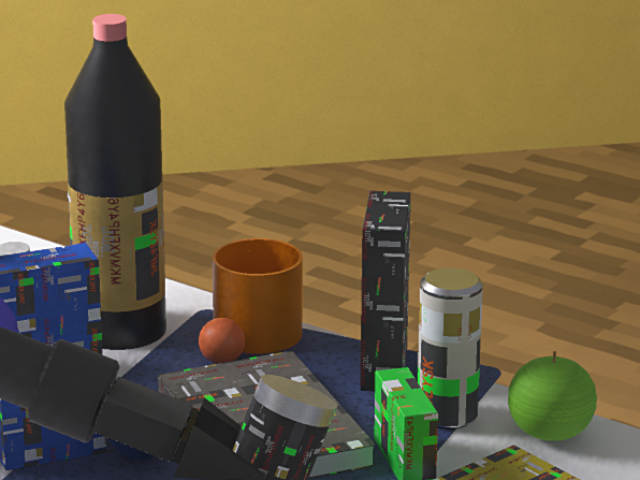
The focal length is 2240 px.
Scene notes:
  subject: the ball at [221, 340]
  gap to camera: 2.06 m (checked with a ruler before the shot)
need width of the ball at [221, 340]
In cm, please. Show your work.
Distance from the camera ≈ 206.0 cm (your figure)
Edge pixels: (199, 340), (244, 340)
Apparent size = 244 − 199 = 45 px
True size = distance from the camera × apparent size ÷ focal length = 206.0 × 45 ÷ 2240 = 4.1 cm
